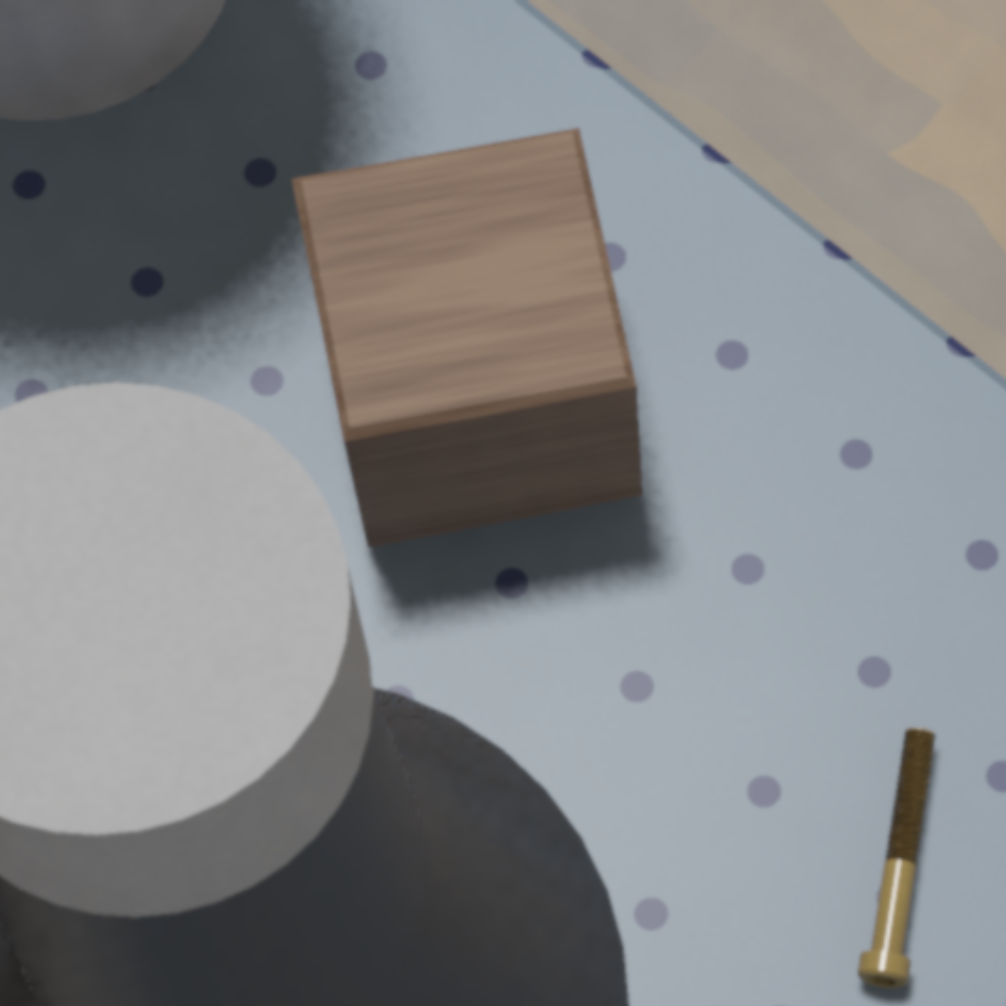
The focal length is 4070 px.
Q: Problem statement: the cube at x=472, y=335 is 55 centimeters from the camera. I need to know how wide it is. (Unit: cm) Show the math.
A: Depth ≈ 55.0 cm (given)
Edge pixels: (330, 364), (618, 307)
Size in pixels = sqrt((618 - 330)^2 + (364 - 307)^2) = 294 px
Physical size = depth * size in pixels / focal length = 55.0 * 294 / 4070 = 4.0 cm
